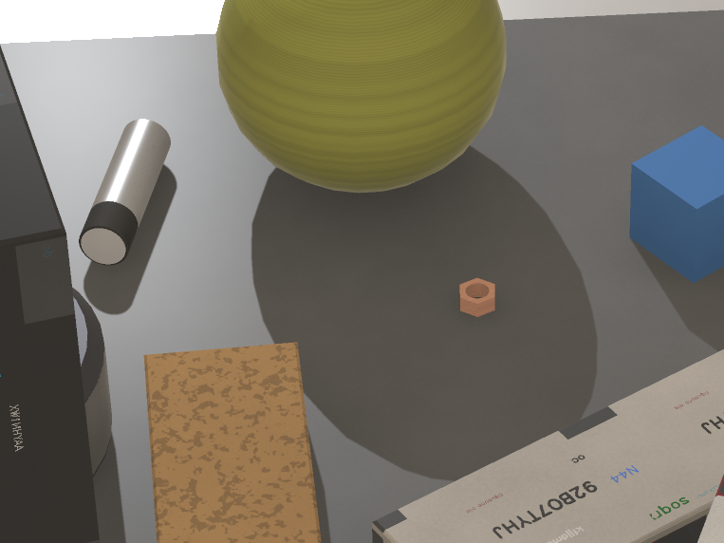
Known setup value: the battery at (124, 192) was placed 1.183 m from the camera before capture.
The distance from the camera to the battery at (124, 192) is 1.183 m.
